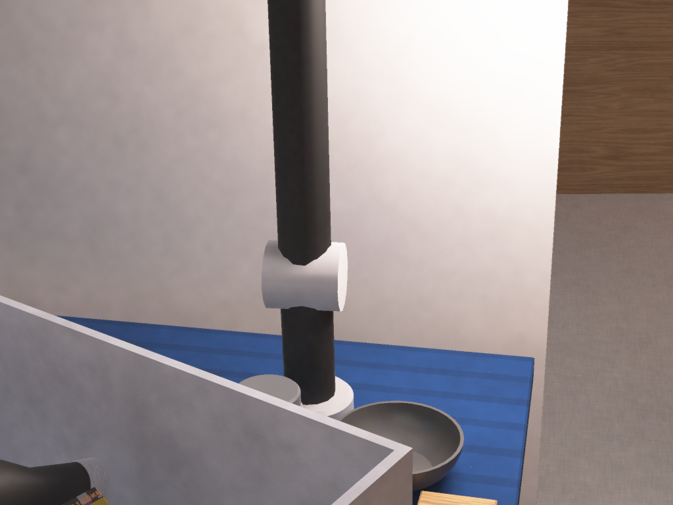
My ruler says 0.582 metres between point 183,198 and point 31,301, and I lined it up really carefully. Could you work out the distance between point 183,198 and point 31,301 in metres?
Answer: In the real scene, point 183,198 and point 31,301 are separated by 0.582 metres, point to point.
